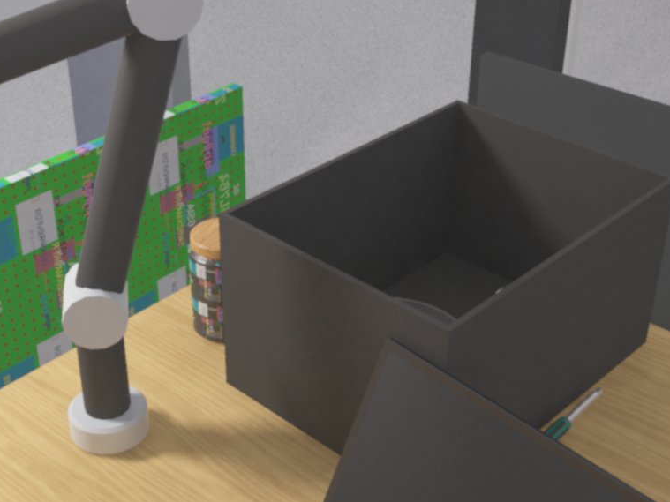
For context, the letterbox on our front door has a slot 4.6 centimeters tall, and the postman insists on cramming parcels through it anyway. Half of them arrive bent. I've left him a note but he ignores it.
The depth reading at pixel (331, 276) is 107 centimeters.
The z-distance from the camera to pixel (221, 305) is 130 centimeters.
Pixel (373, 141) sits 131 centimeters from the camera.
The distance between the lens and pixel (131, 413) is 117 centimeters.
